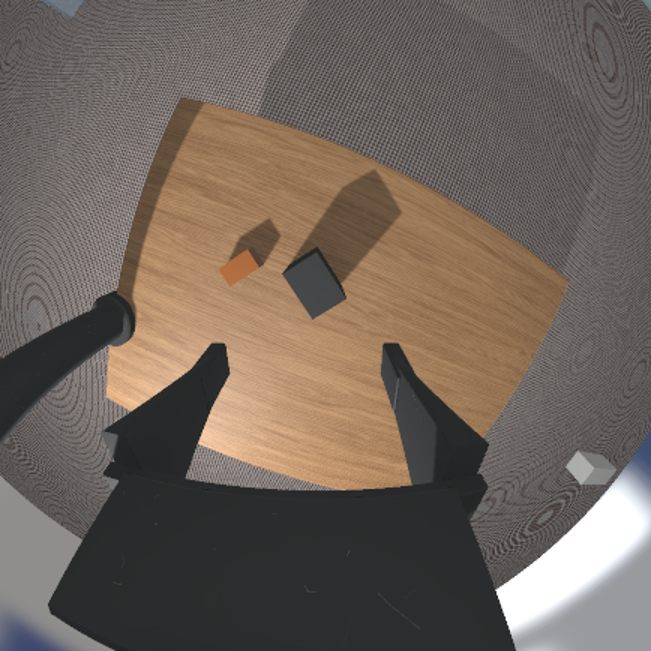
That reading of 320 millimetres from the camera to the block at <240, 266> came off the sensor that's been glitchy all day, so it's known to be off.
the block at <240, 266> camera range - 370 millimetres
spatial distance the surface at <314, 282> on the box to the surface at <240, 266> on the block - 110 millimetres
